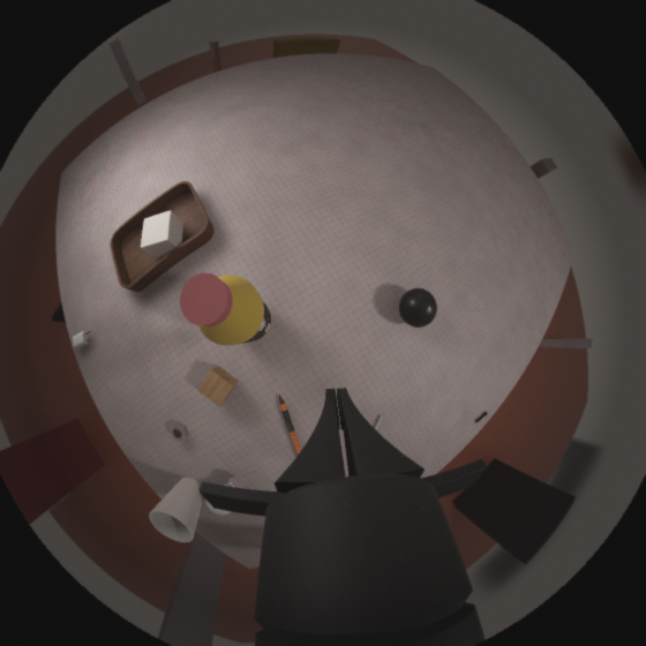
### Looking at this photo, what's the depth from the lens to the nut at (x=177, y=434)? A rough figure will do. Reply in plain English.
I'd say 26 centimeters.

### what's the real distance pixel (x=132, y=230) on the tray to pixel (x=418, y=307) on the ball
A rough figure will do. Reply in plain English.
Looks like 47 centimeters.

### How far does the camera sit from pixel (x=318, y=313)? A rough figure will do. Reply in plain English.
Approximately 31 centimeters.

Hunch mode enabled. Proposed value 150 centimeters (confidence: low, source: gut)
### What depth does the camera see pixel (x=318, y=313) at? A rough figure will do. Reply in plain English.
The depth is 31 centimeters.

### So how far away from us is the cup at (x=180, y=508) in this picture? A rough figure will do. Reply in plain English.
Roughly 18 centimeters.

